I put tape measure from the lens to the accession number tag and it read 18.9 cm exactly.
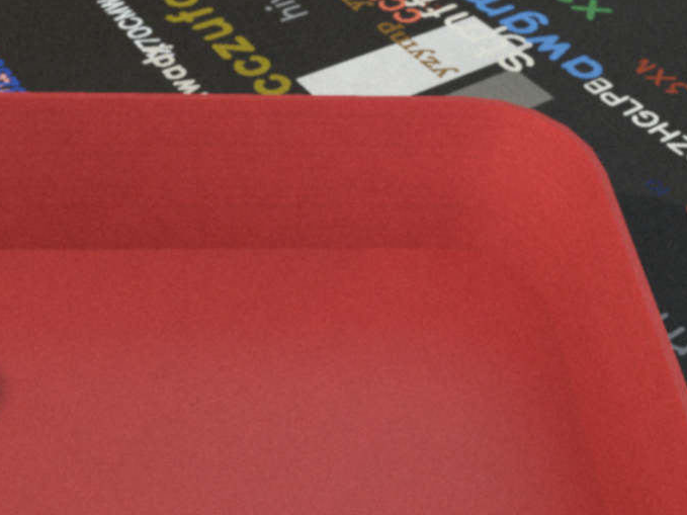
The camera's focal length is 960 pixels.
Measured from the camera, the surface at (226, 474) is 28.3 cm away.
